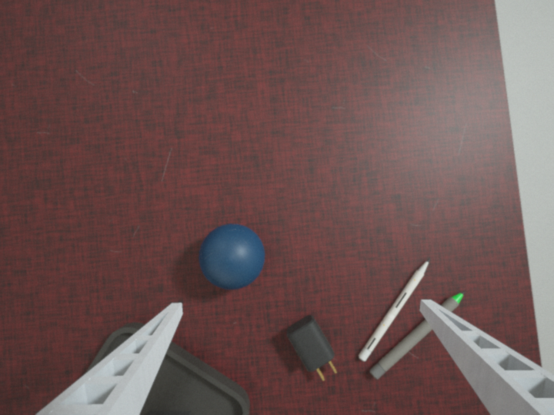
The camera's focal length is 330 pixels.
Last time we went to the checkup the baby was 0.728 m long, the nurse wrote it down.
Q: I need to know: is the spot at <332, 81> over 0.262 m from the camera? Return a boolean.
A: True
